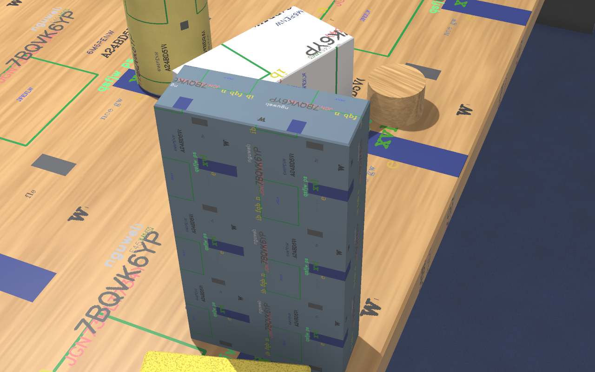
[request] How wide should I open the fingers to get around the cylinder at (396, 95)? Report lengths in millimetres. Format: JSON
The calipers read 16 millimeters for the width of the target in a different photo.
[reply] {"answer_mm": 44}
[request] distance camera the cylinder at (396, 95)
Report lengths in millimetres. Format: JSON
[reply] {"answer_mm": 675}
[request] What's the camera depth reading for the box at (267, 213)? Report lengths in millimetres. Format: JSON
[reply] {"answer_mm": 443}
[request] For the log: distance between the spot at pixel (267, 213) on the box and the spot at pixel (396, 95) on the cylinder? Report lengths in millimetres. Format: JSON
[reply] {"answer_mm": 263}
